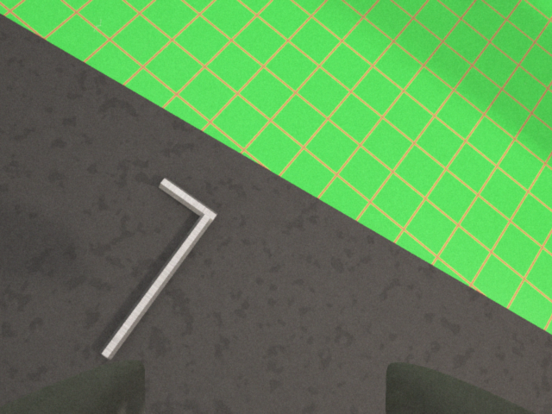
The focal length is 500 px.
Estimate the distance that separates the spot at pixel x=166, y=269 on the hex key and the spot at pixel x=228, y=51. Around 12.4 cm, point to point.
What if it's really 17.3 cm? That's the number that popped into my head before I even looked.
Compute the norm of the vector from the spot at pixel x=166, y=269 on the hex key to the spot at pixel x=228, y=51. They're about 12.4 cm apart.
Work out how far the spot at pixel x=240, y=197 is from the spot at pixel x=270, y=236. approx 2.5 cm
